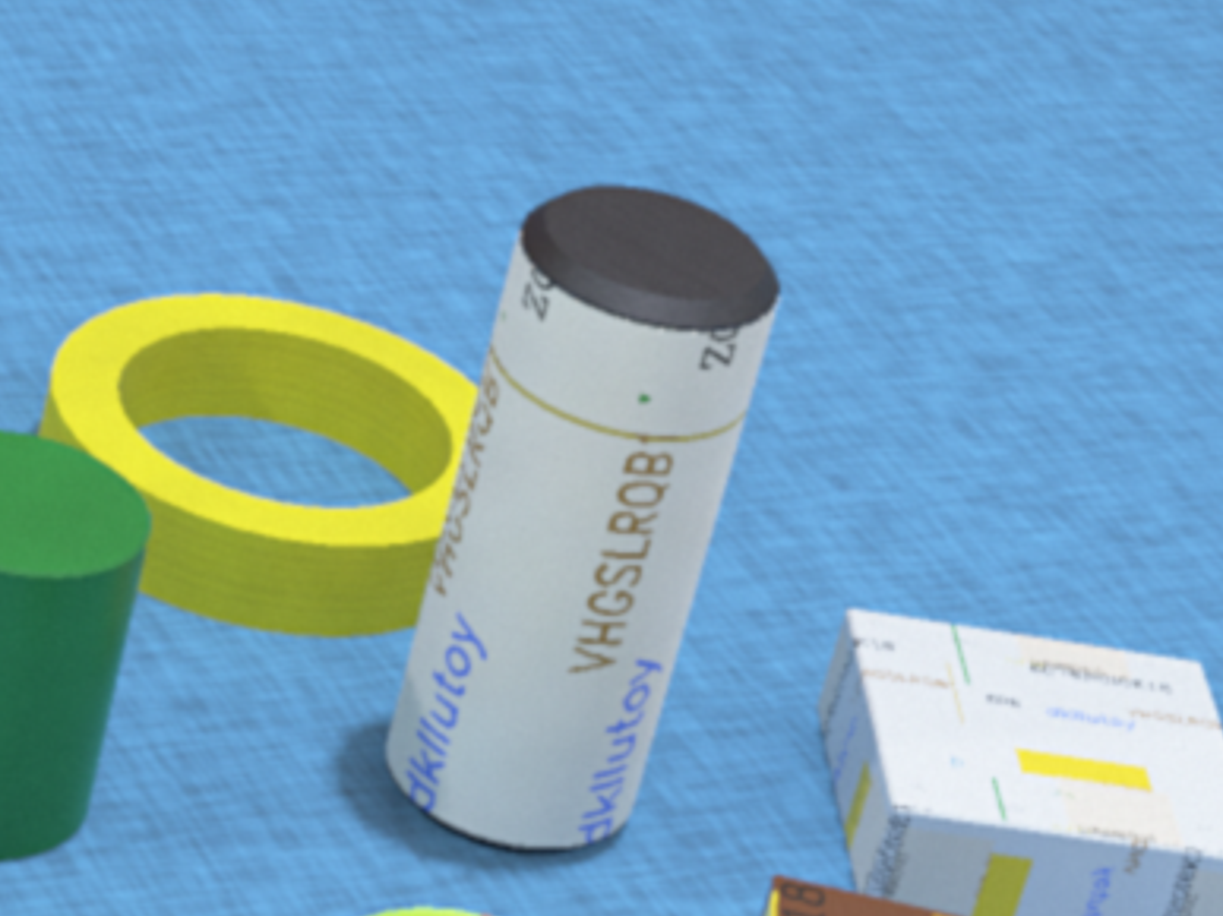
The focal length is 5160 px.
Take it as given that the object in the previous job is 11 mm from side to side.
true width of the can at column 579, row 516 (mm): 52
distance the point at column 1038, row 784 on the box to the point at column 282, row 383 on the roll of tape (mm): 214
